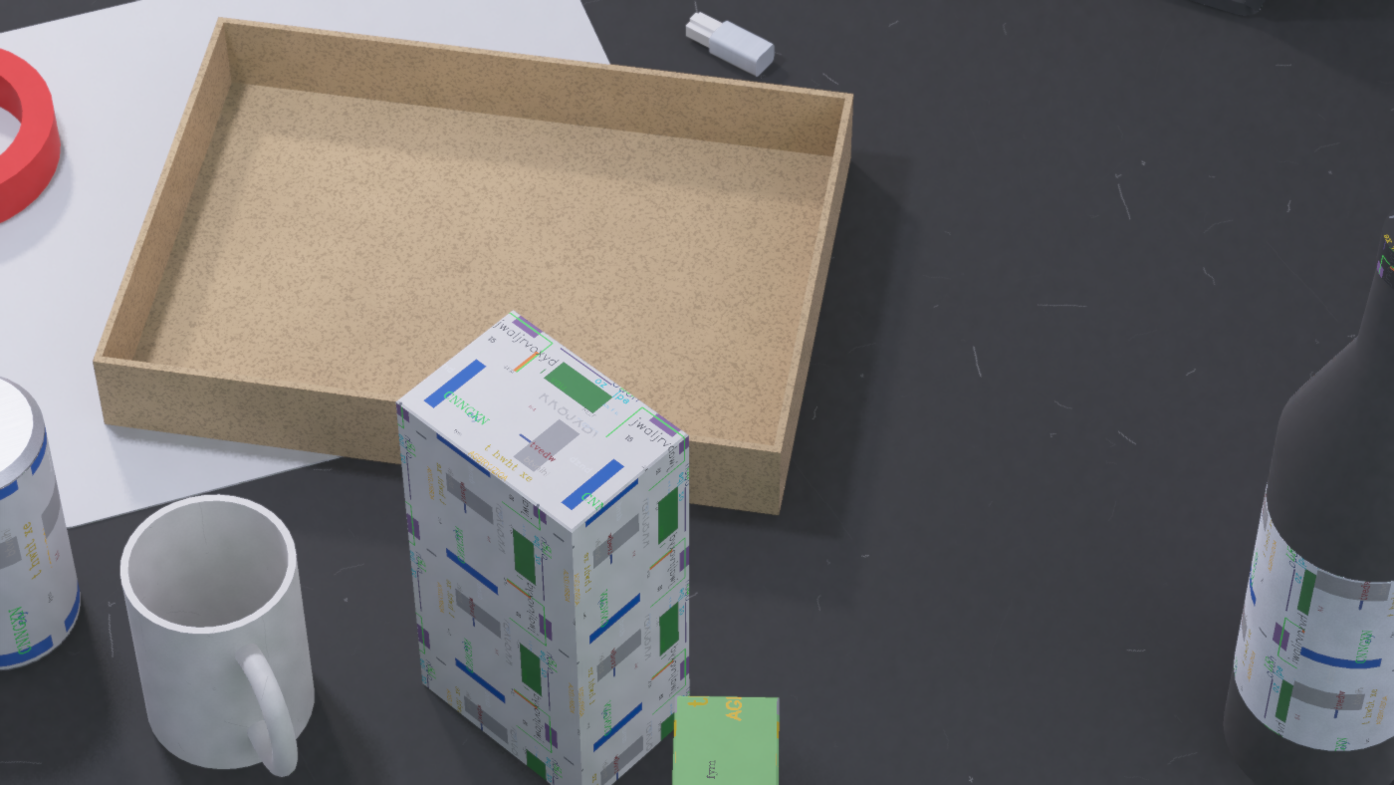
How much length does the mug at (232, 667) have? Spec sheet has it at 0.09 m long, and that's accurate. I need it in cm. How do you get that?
Real size = 9.0 cm (your figure)
Answer: 9.0 cm
